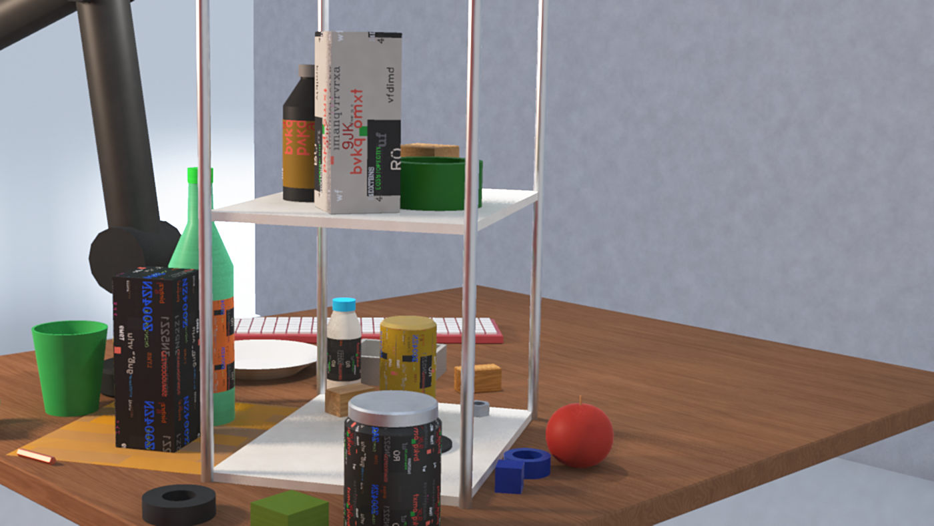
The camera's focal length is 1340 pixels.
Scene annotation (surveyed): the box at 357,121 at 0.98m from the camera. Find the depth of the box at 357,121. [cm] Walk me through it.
Distance ≈ 98.0 cm (from the question)
Answer: 98.0 cm
